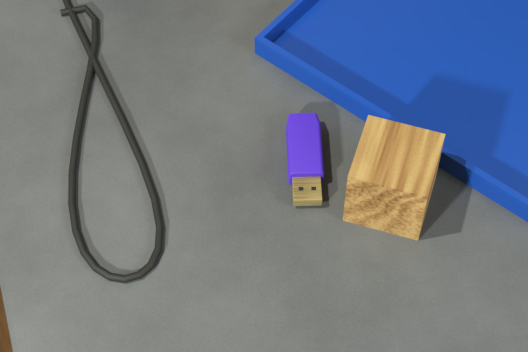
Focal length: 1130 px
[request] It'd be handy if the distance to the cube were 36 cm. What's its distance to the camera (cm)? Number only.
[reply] 44.5
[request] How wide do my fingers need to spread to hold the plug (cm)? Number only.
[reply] 1.5
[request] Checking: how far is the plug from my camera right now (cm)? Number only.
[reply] 47.8
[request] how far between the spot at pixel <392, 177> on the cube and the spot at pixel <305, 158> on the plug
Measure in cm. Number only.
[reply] 4.8
